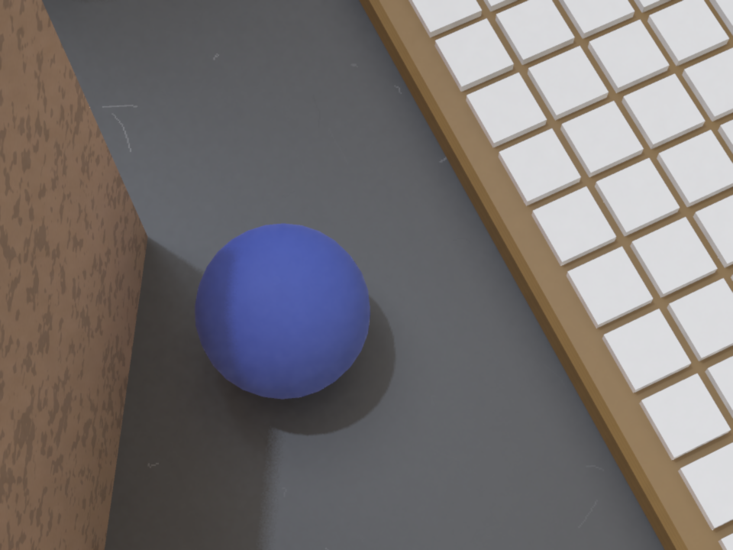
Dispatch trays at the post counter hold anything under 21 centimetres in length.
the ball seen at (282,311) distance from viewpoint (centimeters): 31
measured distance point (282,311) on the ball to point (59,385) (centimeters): 6
